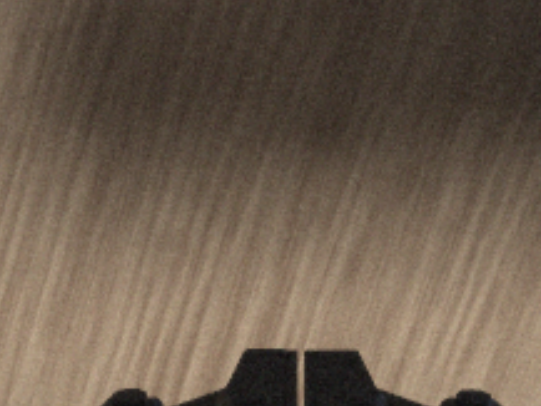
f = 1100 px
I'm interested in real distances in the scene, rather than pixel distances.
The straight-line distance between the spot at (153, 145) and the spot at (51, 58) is 1.2 inches.
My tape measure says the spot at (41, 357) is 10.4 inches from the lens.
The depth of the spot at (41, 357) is 10.4 inches.
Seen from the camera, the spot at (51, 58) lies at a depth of 9.8 inches.
